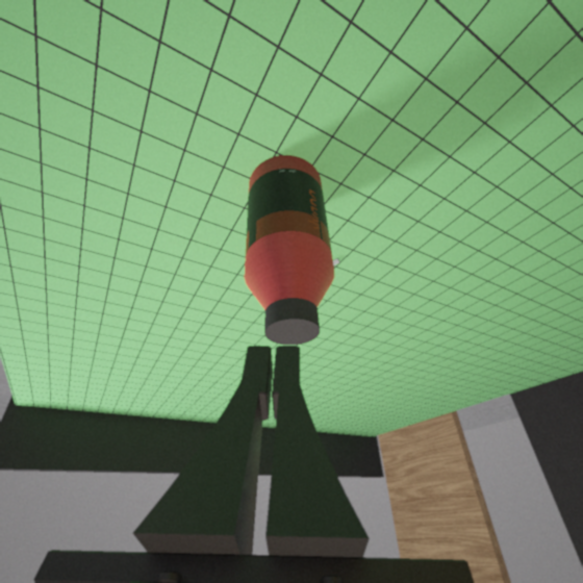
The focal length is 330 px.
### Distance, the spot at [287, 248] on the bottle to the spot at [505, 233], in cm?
Approximately 23.2 cm

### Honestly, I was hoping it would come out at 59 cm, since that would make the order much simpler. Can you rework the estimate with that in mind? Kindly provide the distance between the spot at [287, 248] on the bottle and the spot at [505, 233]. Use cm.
Approximately 23.2 cm

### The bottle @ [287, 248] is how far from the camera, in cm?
Approximately 17.9 cm

